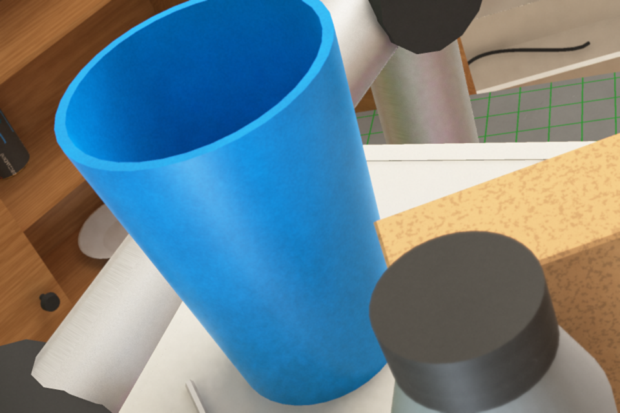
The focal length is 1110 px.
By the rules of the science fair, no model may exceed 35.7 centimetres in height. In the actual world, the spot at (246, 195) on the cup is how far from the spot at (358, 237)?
4.4 centimetres.
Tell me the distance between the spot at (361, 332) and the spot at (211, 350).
6.5 centimetres.
